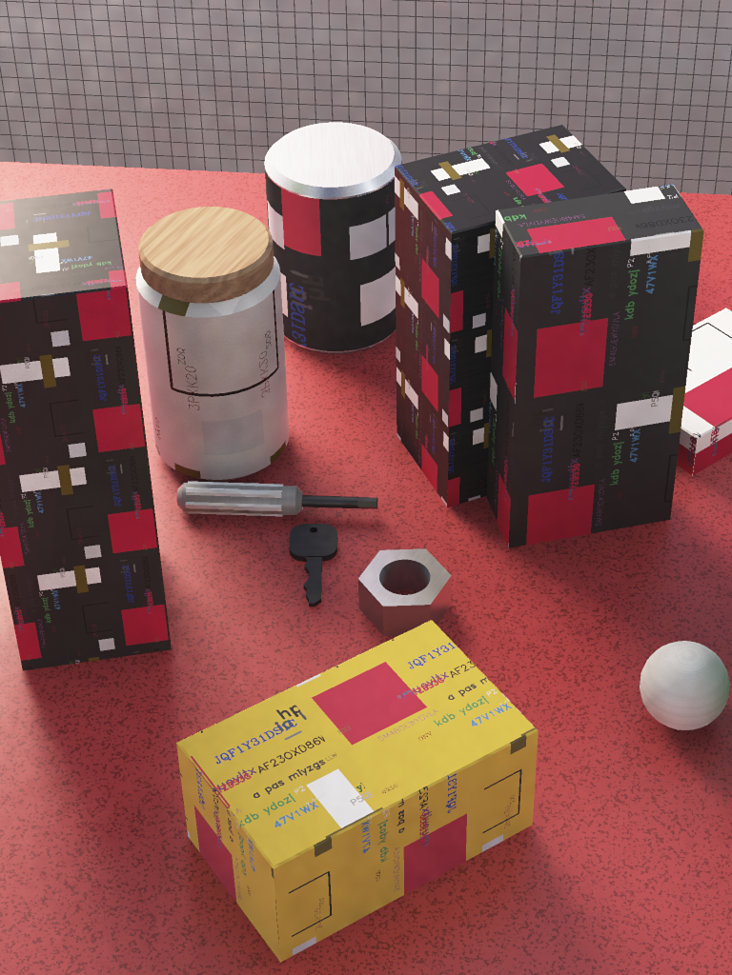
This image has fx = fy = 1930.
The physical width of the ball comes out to 0.039 metres.
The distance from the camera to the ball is 0.844 metres.
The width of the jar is 0.07 metres.
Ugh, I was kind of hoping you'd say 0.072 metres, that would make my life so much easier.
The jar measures 0.07 metres across.
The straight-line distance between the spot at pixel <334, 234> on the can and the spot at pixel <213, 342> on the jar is 0.124 metres.
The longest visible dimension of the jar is 0.14 metres.
